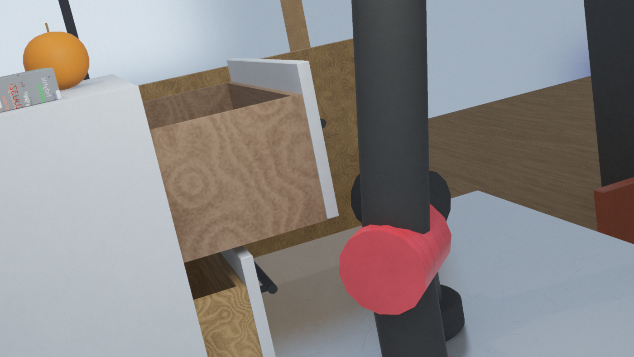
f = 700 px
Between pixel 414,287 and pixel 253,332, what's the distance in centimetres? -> 19.1
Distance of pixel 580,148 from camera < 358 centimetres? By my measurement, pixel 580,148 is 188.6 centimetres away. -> yes
